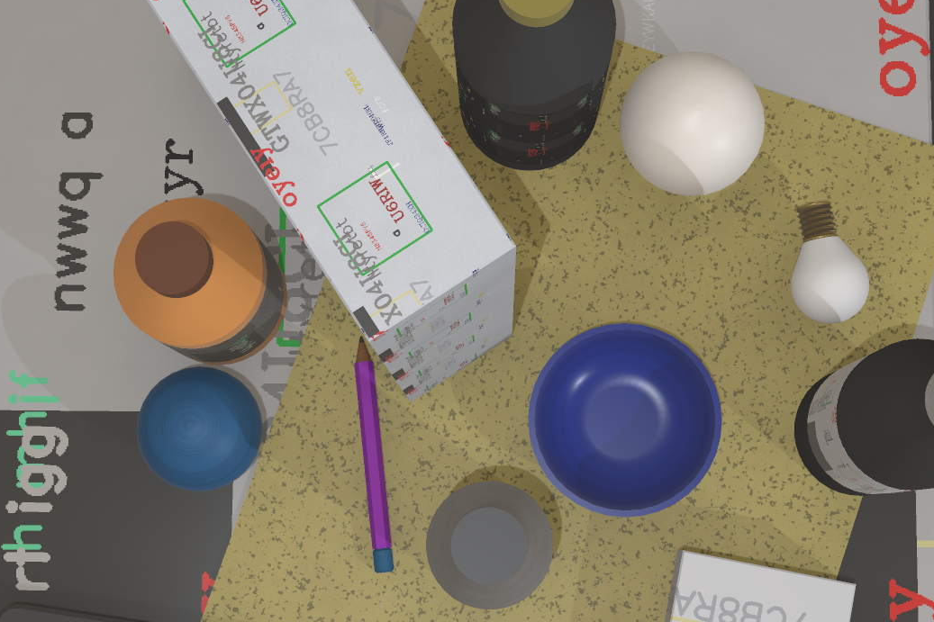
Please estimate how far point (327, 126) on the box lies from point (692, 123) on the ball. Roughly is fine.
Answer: 27 centimeters
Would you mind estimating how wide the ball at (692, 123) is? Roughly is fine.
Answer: 7 centimeters
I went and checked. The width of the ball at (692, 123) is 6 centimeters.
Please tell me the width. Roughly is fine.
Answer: 6 centimeters
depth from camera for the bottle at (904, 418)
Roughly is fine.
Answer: 67 centimeters
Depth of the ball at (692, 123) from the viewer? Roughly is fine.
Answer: 79 centimeters
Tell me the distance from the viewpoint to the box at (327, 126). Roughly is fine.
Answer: 58 centimeters
